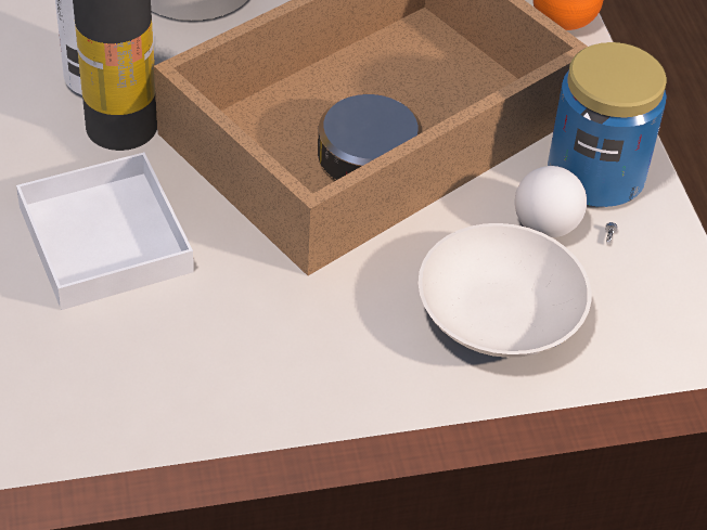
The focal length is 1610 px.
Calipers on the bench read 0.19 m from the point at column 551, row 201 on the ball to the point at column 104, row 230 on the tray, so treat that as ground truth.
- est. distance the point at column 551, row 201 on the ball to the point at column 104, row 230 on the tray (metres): 0.19
